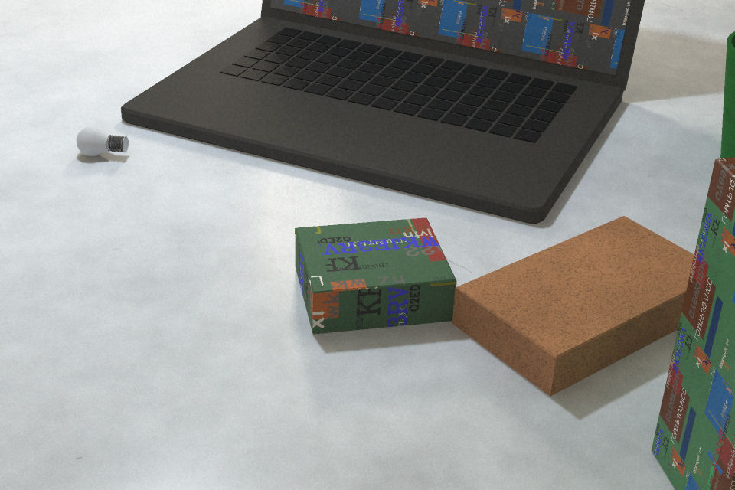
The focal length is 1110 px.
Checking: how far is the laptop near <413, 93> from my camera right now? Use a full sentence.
Relative to the camera, the laptop near <413, 93> sits at a depth of 86.6cm.
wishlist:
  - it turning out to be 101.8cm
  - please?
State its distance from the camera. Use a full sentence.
The camera sees the laptop near <413, 93> at a depth of 86.6cm.
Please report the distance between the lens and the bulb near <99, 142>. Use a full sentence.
The camera sees the bulb near <99, 142> at a depth of 77.9cm.
